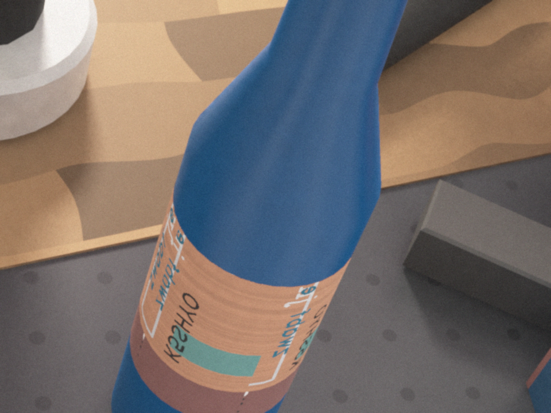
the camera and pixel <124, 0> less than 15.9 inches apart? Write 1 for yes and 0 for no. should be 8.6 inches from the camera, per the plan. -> 0
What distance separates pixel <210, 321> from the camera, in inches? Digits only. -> 15.6
